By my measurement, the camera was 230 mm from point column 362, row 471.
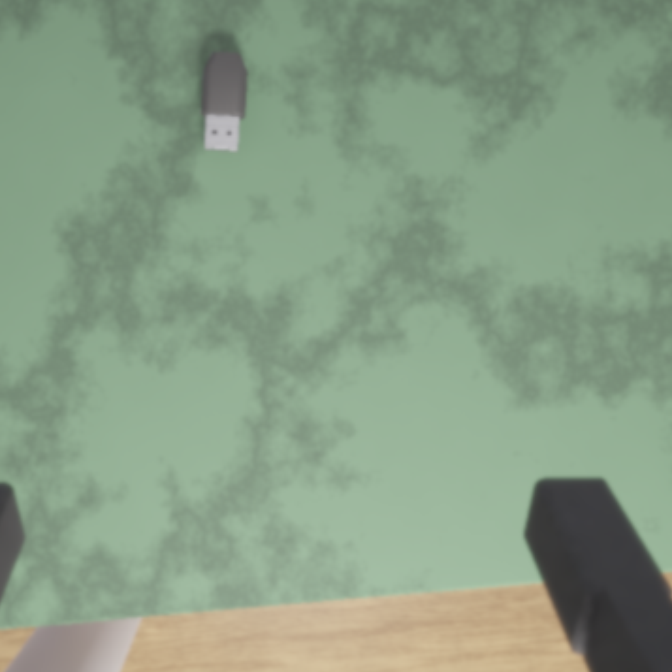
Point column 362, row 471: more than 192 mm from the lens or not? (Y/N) Y.
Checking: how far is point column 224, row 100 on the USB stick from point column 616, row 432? 155 mm.
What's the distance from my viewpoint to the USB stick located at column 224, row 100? 217 mm.
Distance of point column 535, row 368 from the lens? 235 mm.
